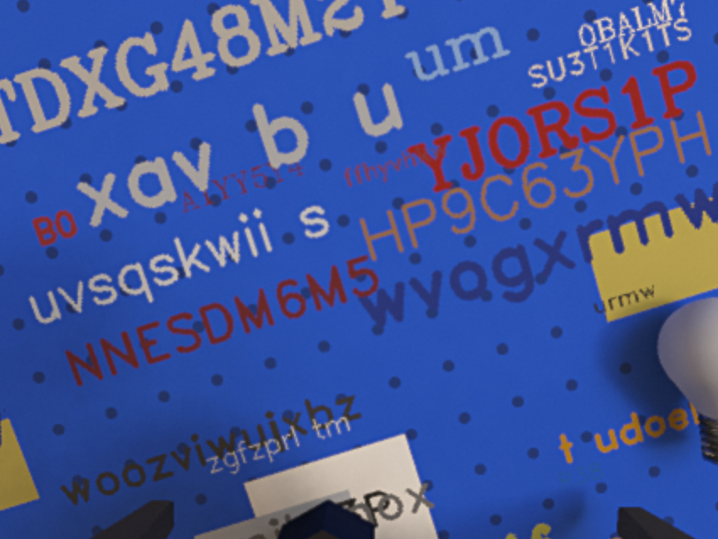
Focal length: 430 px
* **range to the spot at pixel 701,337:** 9.3 cm
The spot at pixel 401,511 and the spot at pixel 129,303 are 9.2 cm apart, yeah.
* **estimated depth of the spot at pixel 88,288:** 11.7 cm
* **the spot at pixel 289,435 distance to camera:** 11.7 cm
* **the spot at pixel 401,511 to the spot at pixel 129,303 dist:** 9.2 cm
